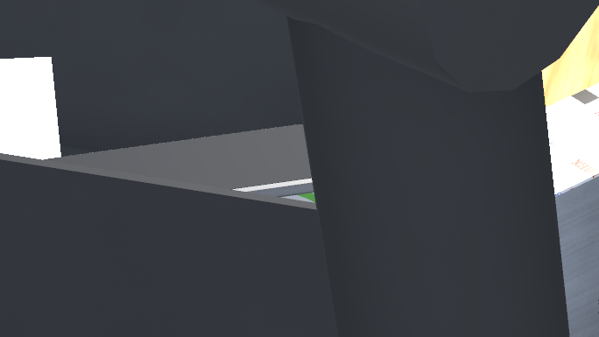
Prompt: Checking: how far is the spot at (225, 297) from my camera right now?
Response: 1708 mm

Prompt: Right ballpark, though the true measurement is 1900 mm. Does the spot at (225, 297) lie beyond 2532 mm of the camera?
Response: no

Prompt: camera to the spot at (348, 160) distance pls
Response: 1331 mm

